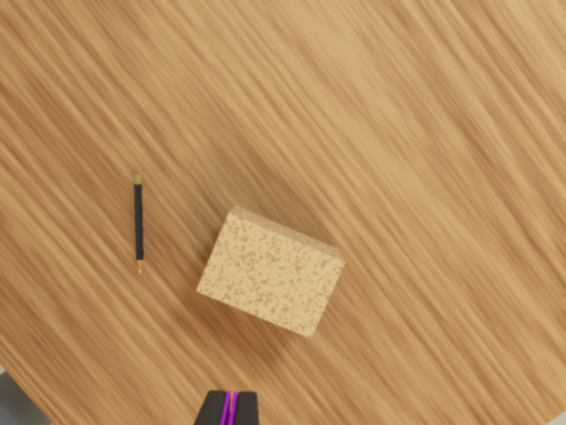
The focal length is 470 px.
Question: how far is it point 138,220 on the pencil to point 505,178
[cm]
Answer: Straight line: 33.1 centimetres.

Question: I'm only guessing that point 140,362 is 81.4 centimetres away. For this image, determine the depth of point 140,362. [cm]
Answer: 44.5 centimetres, roughly.

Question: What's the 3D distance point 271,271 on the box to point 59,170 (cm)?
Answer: Looks like 21.6 centimetres.

